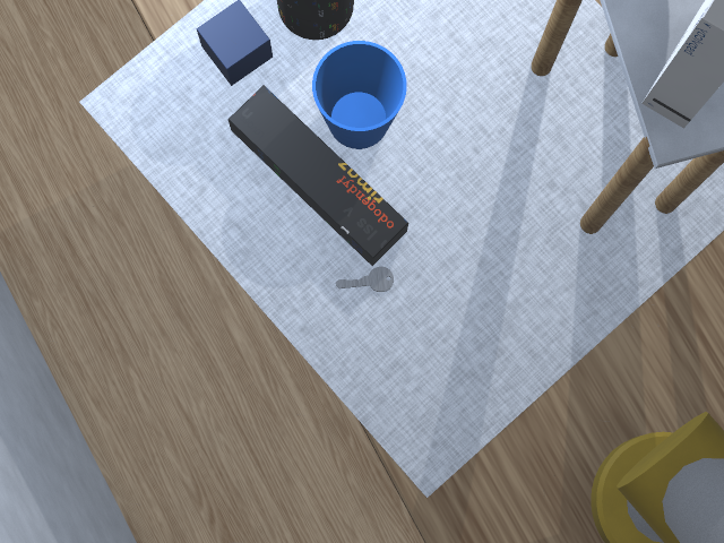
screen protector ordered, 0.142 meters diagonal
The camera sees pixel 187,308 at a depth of 1.926 meters.
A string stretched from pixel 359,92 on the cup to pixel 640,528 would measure 0.463 meters.
